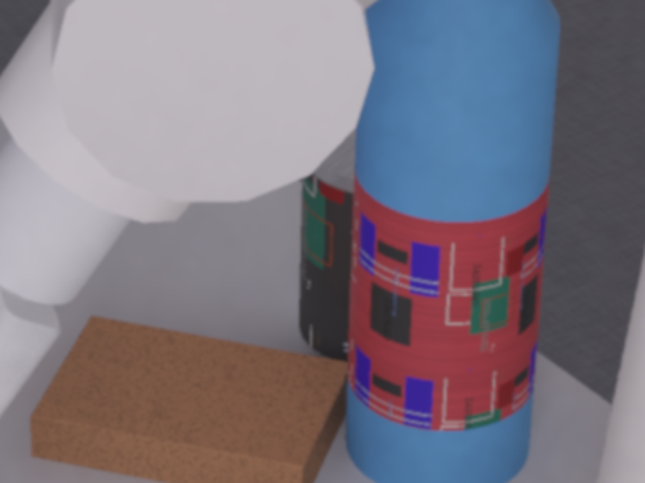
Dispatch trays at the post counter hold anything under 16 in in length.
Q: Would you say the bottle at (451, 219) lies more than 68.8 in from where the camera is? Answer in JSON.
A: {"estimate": false}
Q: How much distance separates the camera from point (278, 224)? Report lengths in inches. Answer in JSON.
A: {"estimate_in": 68.4}
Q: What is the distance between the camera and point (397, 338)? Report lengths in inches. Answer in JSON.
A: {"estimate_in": 59.1}
